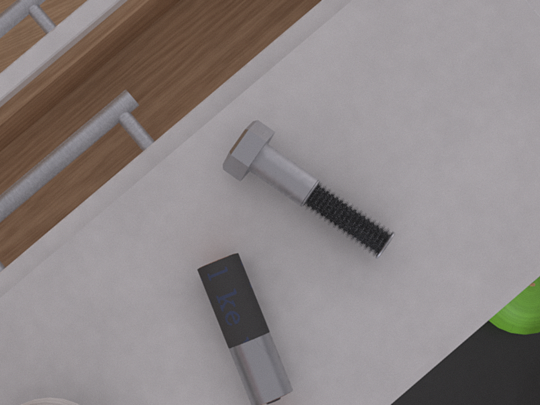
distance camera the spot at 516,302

108 centimetres

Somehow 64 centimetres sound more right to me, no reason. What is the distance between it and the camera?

108 centimetres

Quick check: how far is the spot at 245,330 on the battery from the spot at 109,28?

23 centimetres

